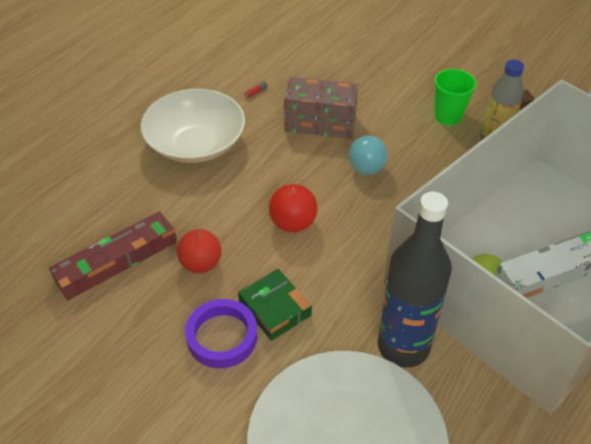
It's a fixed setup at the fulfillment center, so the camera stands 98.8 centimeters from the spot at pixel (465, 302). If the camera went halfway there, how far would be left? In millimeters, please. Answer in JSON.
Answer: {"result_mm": 494}
